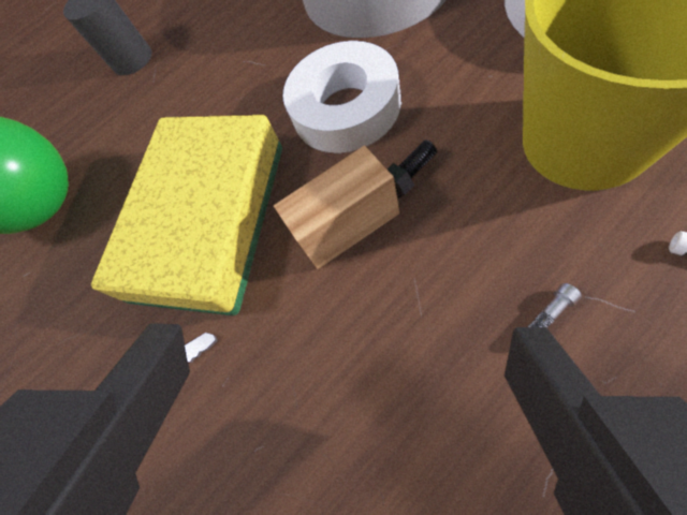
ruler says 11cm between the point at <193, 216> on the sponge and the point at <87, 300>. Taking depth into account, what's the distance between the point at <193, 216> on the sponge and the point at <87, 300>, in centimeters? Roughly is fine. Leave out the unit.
11
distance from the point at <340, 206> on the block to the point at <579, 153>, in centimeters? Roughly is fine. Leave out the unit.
13
